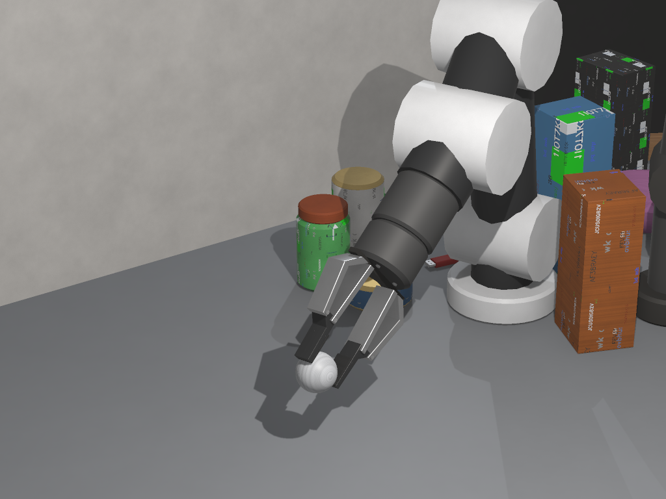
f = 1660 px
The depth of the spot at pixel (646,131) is 2.32m.
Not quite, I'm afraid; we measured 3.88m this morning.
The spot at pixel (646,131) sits 3.88m from the camera.
